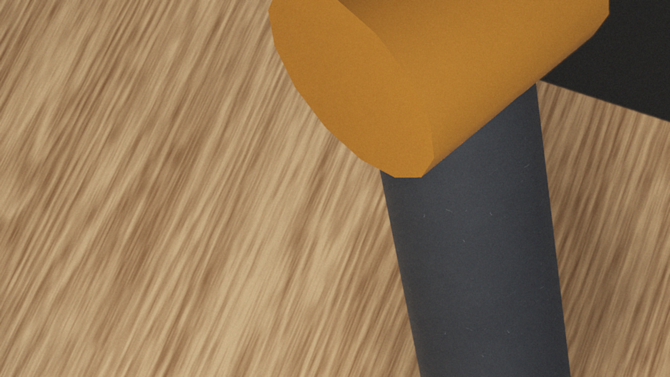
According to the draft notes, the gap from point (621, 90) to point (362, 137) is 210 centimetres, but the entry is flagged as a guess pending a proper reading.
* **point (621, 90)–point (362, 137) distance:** 169 centimetres
